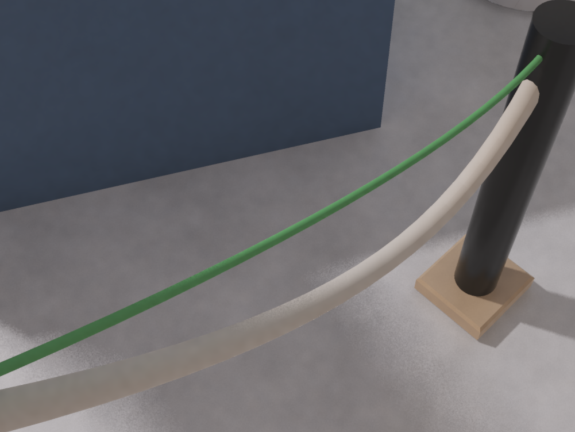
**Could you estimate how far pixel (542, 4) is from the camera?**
I'd estimate 34.4 cm.

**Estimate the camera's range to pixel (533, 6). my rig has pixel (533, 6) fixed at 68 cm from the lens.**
68 cm from the camera.

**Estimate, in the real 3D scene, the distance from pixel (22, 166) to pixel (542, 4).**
I get 36.6 cm.

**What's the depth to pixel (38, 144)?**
53.5 cm.

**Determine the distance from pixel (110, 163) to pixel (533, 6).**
39.1 cm

